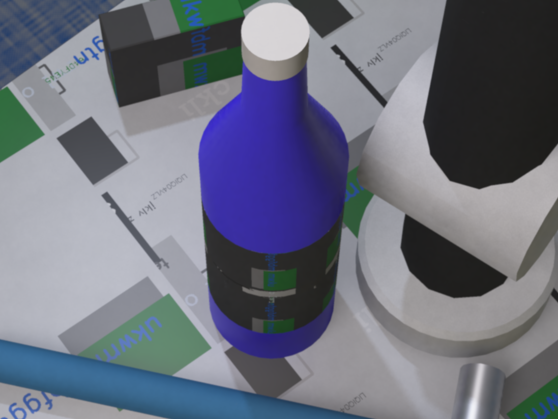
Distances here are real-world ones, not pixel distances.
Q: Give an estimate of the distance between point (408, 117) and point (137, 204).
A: 24 centimetres
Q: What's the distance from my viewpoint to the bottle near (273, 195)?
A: 78.1 centimetres
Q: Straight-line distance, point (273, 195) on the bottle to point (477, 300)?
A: 20.7 centimetres
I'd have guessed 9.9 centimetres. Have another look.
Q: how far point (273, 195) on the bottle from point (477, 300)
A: 20.7 centimetres
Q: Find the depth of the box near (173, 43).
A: 98.7 centimetres
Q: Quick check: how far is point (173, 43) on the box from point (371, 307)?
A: 20.2 centimetres
